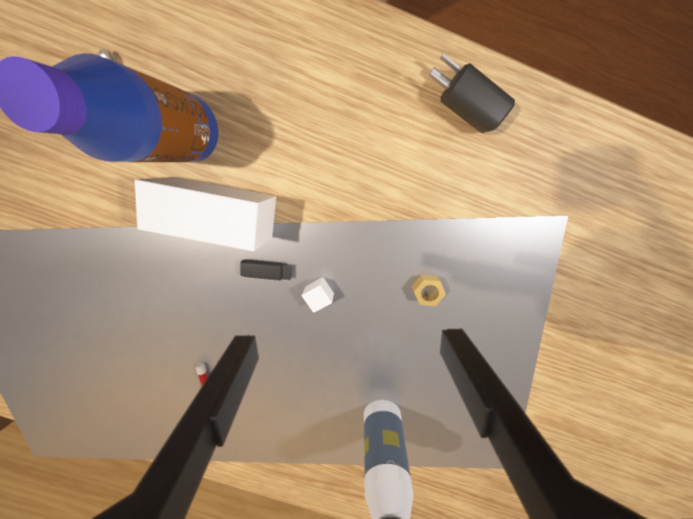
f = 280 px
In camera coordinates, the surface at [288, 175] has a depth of 25.1 cm.
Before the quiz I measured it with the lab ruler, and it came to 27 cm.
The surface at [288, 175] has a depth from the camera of 27 cm.
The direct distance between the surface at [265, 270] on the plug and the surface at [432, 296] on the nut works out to 17.4 cm.
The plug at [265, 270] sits 28.9 cm from the camera.
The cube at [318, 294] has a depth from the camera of 28.2 cm.
